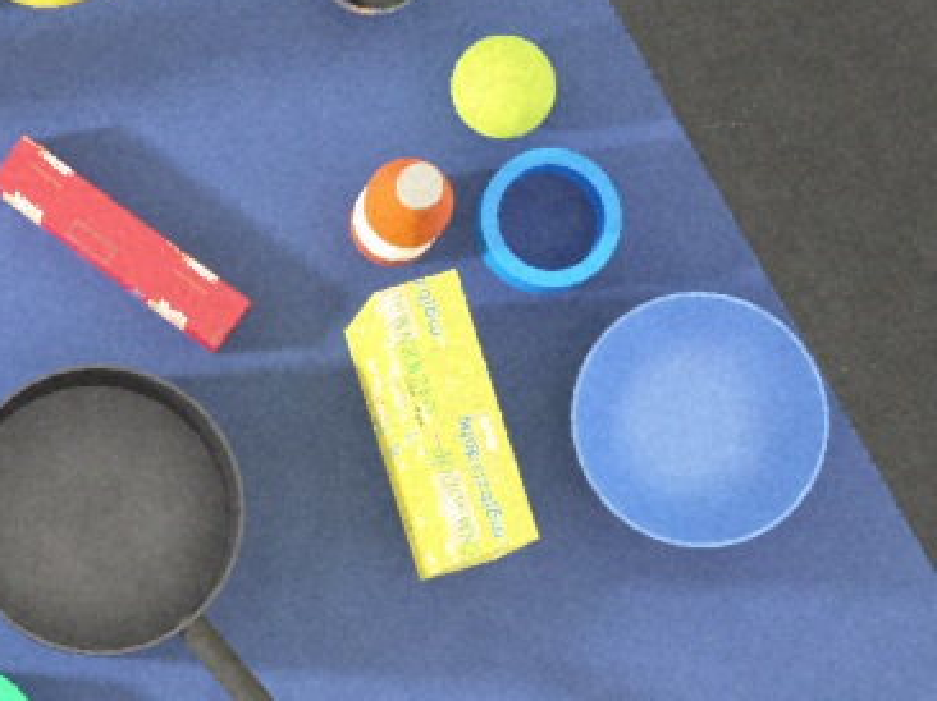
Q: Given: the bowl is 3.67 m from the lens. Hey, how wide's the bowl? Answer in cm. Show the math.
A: Depth: about 367.0 cm, as given
Edges: (572, 419), (828, 419)
Size in the image = 828 - 572 = 256 px
Focal length: about 5090 px
Real size = depth * size in the image / focal length = 367.0 * 256 / 5090 = 18.5 cm
